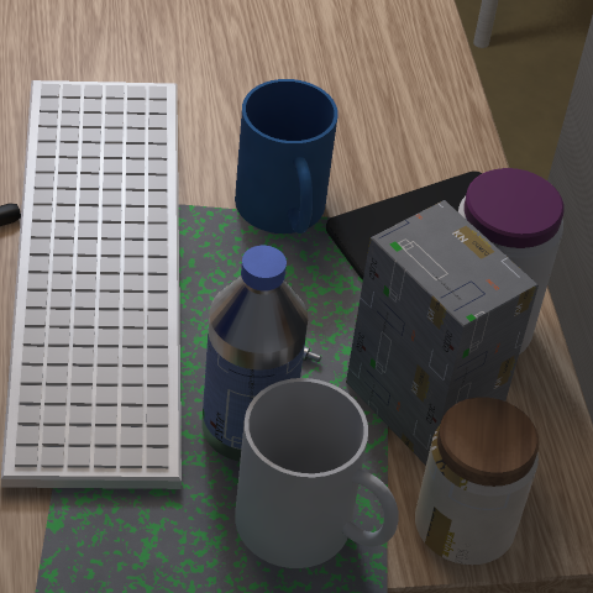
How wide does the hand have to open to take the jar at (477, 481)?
Roughly 7.1cm
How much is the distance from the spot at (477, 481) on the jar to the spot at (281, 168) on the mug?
Roughly 34.2cm
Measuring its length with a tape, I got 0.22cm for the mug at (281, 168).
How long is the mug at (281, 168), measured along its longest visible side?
0.22cm can't be right. It looks like about 12.7cm.
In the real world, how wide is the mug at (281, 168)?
Roughly 7.6cm
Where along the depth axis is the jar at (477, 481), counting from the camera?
Roughly 112.1cm
